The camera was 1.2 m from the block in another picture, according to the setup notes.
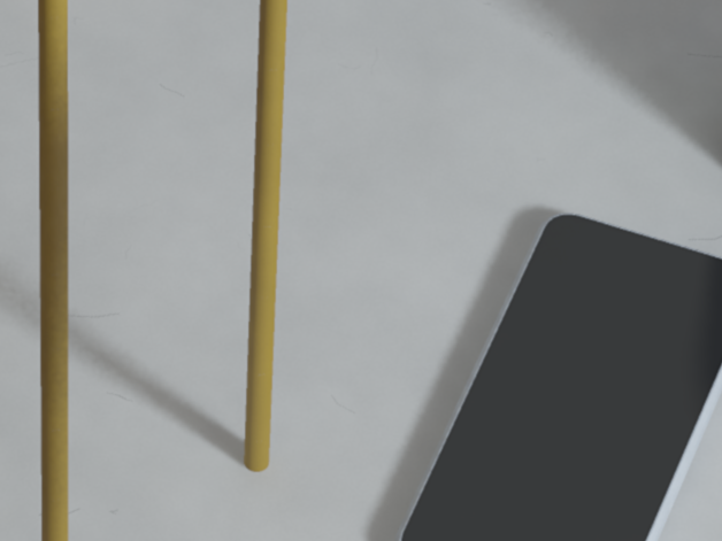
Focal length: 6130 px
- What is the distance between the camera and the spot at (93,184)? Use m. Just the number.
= 1.92
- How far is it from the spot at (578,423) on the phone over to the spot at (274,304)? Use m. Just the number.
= 0.12
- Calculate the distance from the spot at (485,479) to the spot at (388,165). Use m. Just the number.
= 0.13
